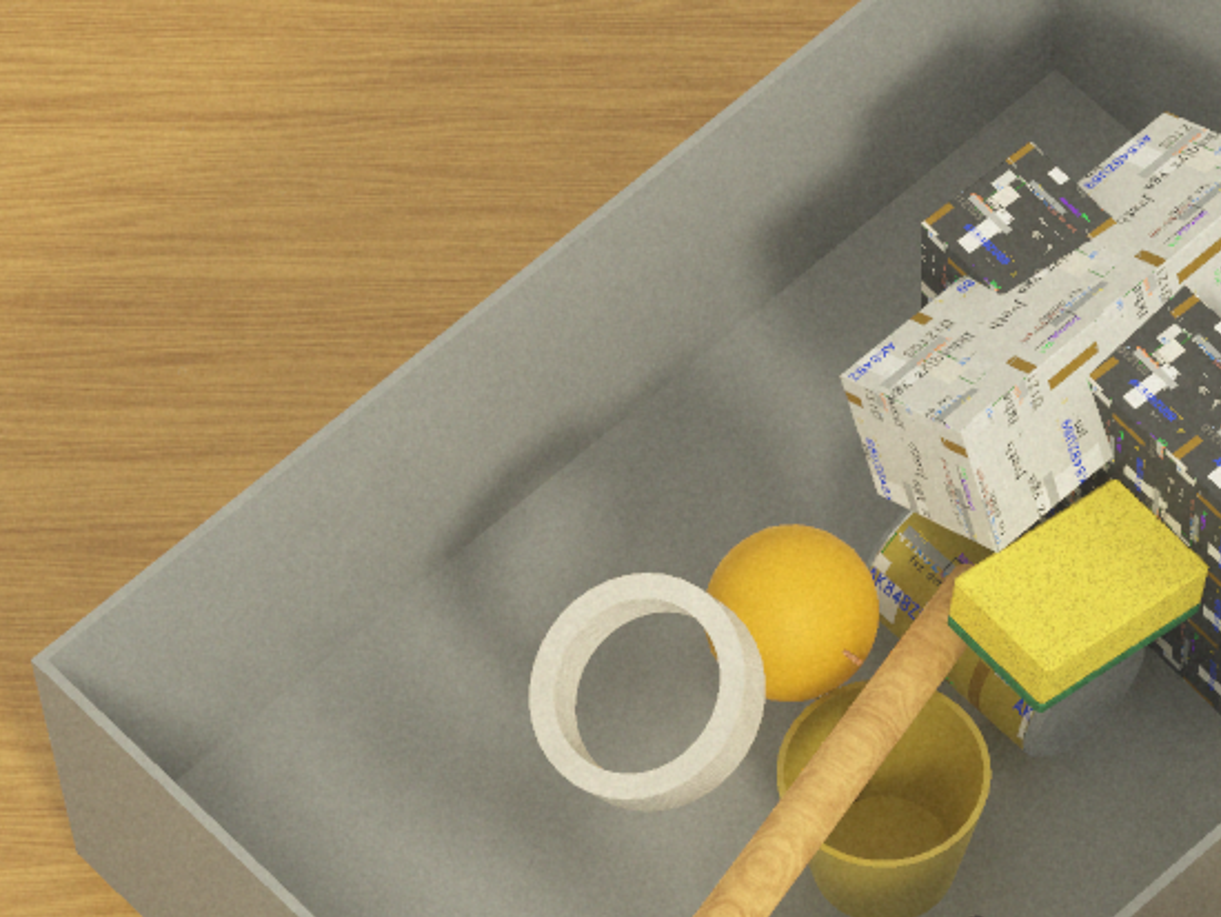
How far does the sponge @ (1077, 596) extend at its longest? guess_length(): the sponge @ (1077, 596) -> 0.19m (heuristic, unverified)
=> About 0.1m.
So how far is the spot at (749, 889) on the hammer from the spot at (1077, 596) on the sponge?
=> About 0.21m.
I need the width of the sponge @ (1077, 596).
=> About 0.07m.
